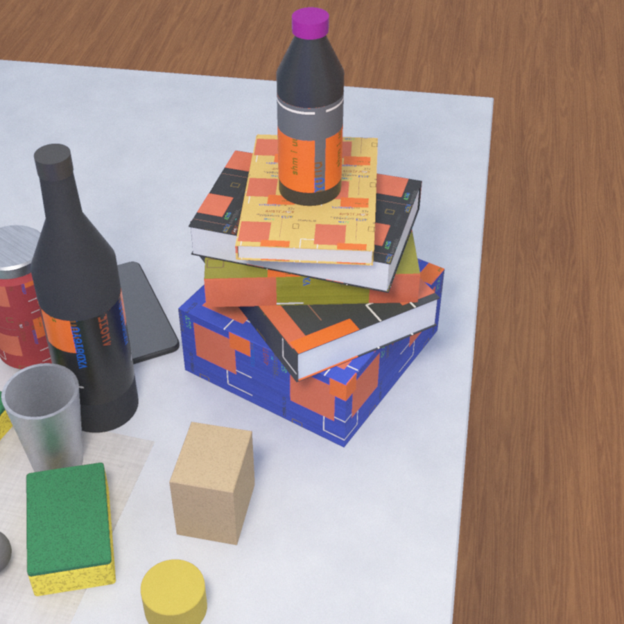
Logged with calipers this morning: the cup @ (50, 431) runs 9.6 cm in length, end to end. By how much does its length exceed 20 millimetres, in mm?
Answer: 76
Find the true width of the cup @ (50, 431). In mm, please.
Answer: 60
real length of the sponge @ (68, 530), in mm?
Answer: 112
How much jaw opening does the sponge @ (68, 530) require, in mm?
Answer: 73
